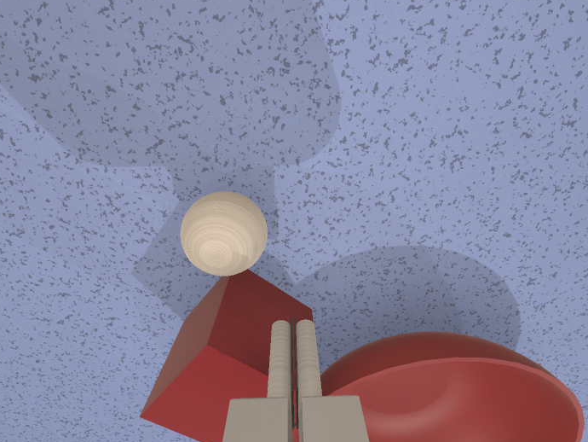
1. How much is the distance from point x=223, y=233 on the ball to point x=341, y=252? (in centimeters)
approximately 8 centimetres
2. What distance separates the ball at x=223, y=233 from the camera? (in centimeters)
approximately 12.3 centimetres
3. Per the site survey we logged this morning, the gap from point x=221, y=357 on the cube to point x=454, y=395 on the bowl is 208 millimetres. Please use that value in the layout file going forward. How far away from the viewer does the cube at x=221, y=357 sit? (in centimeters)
approximately 12.2 centimetres
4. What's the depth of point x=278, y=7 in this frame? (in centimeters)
approximately 12.1 centimetres
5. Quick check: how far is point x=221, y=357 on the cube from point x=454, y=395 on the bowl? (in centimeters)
20.8 centimetres
